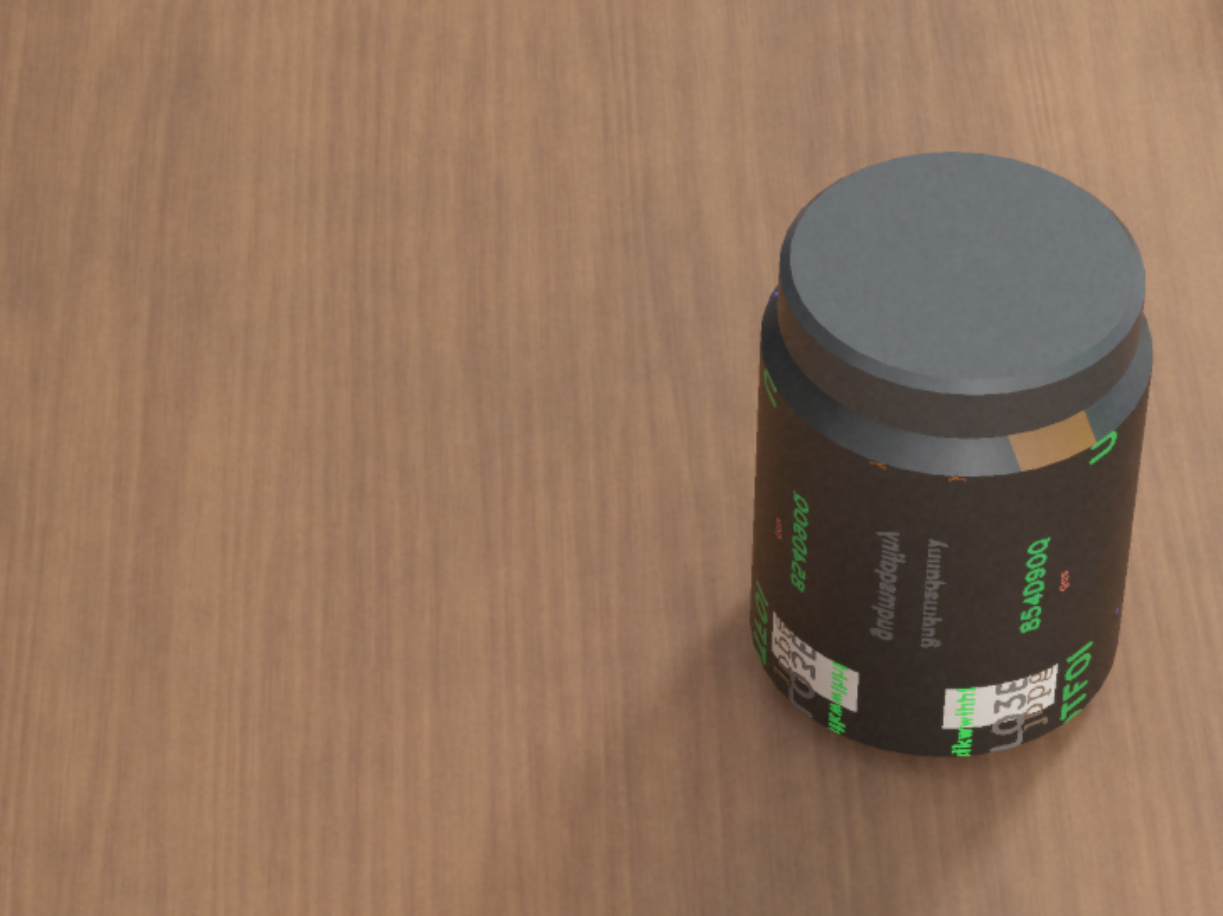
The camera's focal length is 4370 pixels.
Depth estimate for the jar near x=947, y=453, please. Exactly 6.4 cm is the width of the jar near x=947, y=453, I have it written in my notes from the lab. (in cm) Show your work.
Physical size ≈ 6.4 cm, as given
Endpoints: (757, 446), (1139, 462)
Size in pixels = √((1139 − 757)² + (462 − 446)²) = 382 px
Depth = focal length × physical size / size in pixels = 4370 × 6.4 / 382 = 73.2 cm
